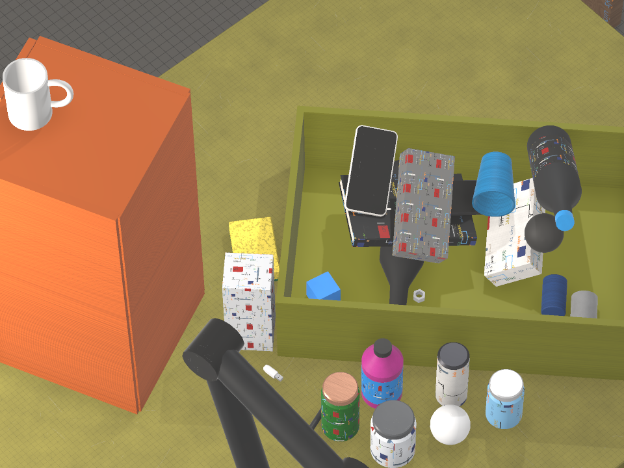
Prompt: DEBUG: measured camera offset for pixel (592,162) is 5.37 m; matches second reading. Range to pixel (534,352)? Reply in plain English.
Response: Along the camera's viewing axis, pixel (534,352) is 5.17 m out.

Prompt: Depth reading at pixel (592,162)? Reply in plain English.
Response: Measured from the camera, pixel (592,162) is 5.37 m away.

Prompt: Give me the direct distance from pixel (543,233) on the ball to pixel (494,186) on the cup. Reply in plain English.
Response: The direct distance between pixel (543,233) on the ball and pixel (494,186) on the cup works out to 0.12 m.

